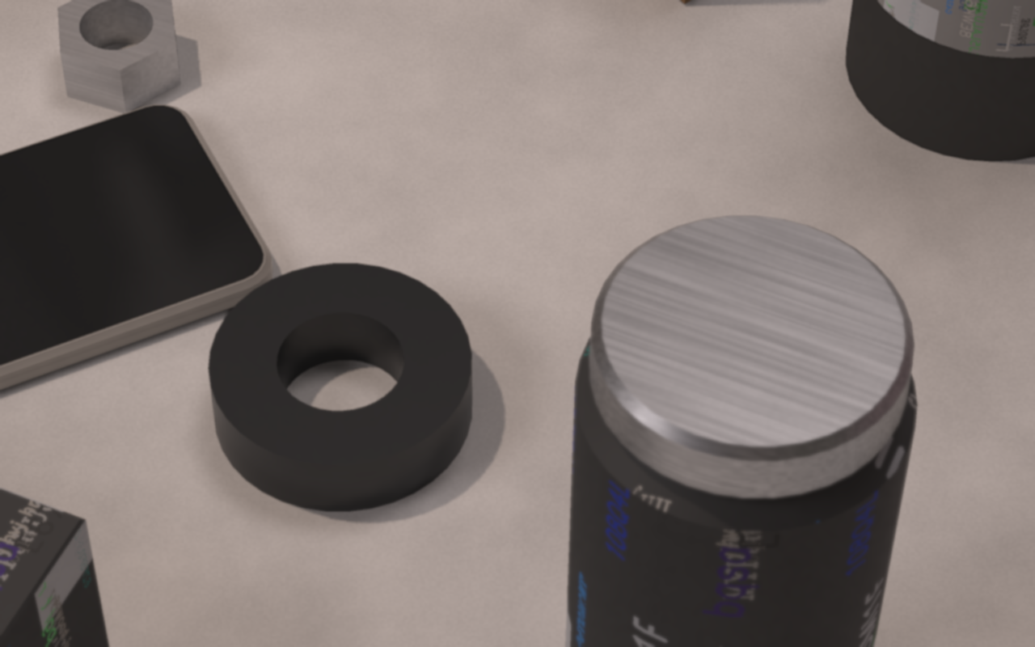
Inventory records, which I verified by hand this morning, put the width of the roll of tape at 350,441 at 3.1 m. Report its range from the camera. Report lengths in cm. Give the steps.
3.1 m can't be right, so I'll go by the picture.
Actual size ≈ 6.5 cm
Edges: (210, 387), (471, 387)
Size in pixels = 471 - 210 = 261 px
Focal length ≈ 2760 px
Depth = focal length × actual size / size in pixels = 2760 × 6.5 / 261 = 68.7 cm
